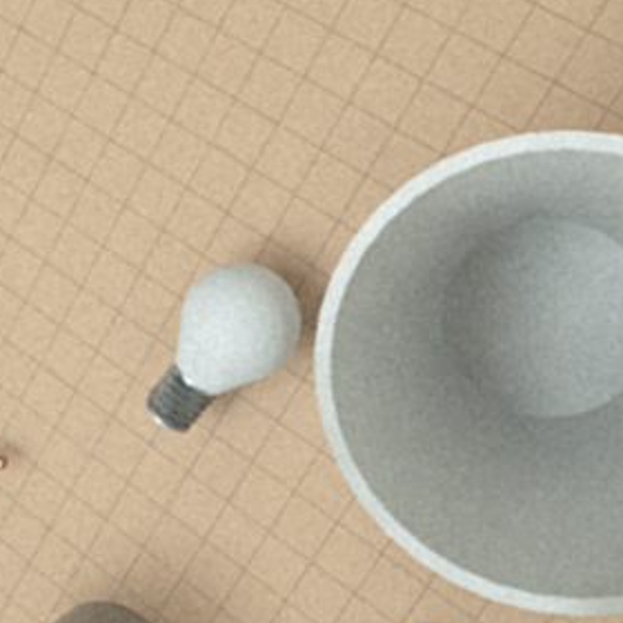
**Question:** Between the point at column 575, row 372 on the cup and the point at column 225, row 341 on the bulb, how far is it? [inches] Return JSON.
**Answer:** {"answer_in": 3.8}

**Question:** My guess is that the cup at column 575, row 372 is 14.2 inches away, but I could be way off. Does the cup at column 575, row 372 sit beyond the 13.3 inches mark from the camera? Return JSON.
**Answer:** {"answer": false}

